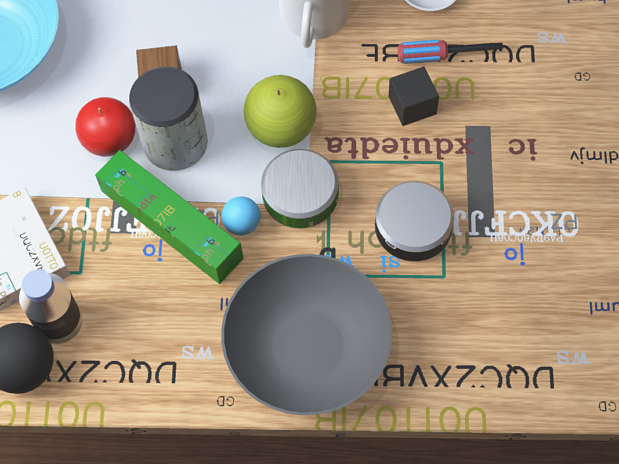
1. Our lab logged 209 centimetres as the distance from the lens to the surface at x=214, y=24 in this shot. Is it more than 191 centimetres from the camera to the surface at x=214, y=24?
Yep.
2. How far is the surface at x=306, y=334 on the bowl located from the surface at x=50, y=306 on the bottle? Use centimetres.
37
